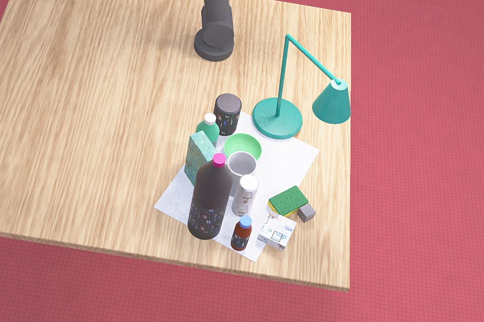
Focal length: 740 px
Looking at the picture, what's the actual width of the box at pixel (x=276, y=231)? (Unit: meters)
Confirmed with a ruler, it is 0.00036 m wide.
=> 0.00036 m can't be right. It looks like about 0.07 m.
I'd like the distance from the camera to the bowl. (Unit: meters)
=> About 2.09 m.
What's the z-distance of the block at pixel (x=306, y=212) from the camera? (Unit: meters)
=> About 1.95 m.
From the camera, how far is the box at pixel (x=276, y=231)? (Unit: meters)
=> About 1.91 m.
